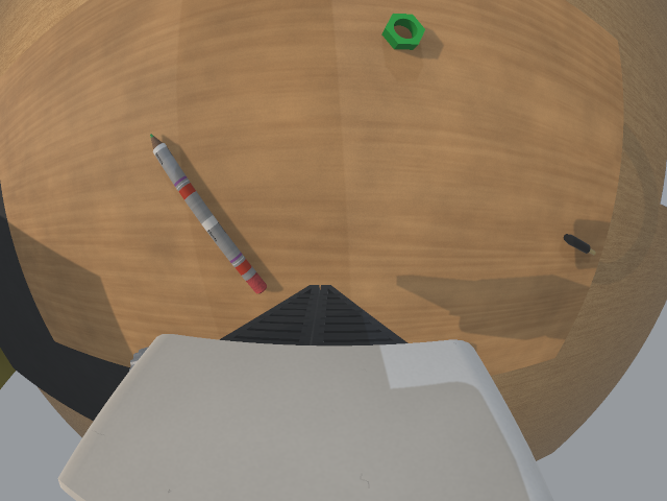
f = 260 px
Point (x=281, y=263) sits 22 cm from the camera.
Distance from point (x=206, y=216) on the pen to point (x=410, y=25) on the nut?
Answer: Roughly 21.5 cm
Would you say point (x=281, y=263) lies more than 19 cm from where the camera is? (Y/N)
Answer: Y
